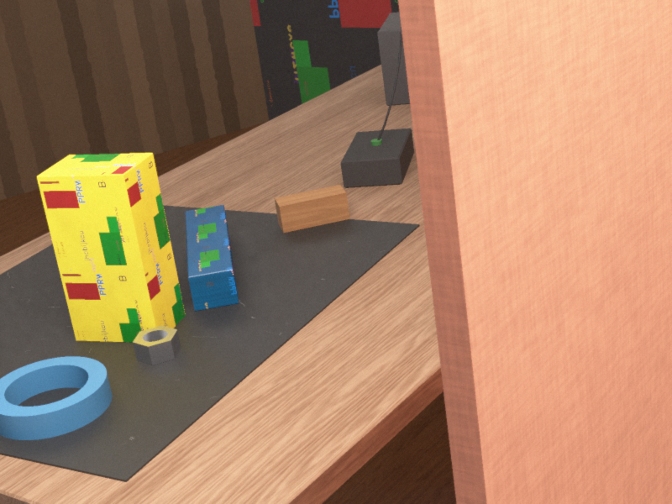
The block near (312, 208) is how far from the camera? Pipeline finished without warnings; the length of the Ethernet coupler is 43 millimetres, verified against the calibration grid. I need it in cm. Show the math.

Physical size ≈ 8.5 cm
Edge pixels: (277, 215), (347, 201)
Size in pixels = √((347 - 277)² + (215 - 201)²) = 71 px
Focal length ≈ 1230 px
Depth = focal length × physical size / size in pixels = 1230 × 8.5 / 71 = 147.3 cm
